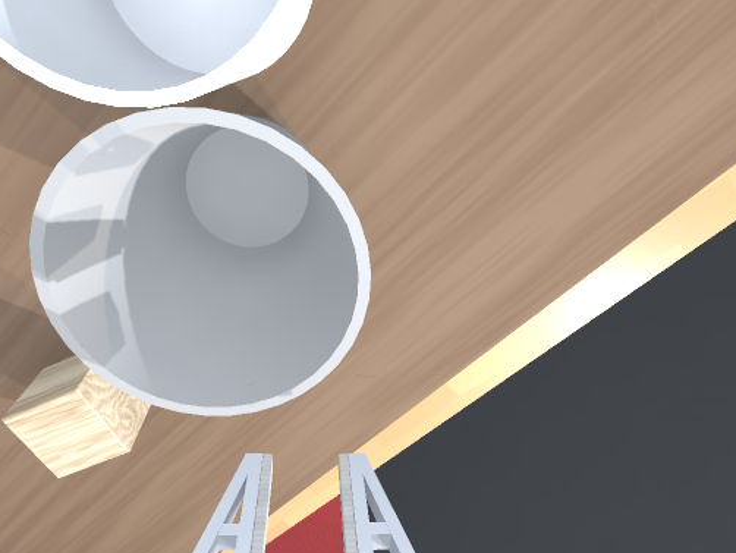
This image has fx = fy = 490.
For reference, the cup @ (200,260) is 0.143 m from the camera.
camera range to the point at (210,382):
0.106 m
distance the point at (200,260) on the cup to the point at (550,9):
0.124 m
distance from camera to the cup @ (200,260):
0.143 m
